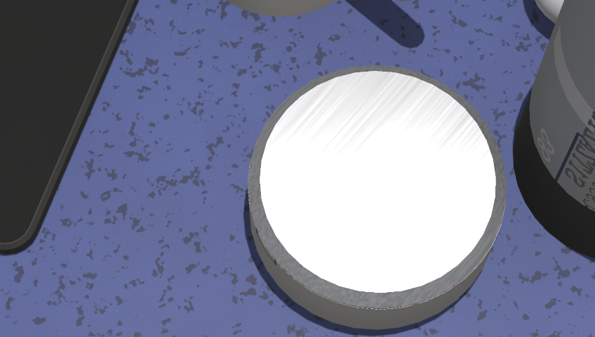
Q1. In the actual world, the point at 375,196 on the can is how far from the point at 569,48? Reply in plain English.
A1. It comes to 9.1 centimeters.

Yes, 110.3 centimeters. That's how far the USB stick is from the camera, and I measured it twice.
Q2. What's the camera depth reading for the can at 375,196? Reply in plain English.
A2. It's roughly 49.1 centimeters from the lens.

